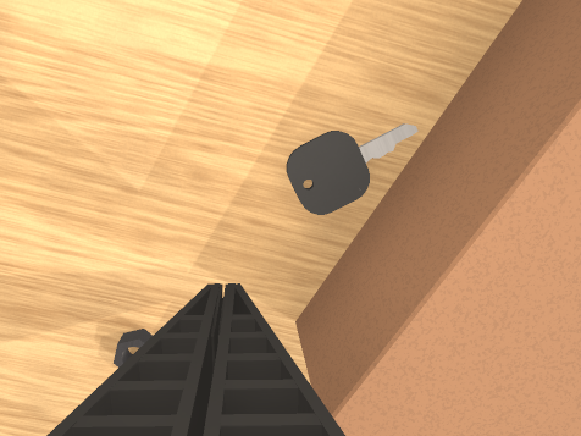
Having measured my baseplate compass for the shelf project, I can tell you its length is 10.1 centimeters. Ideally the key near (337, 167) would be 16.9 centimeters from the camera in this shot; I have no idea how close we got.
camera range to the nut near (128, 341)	15.1 centimeters
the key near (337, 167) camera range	14.9 centimeters
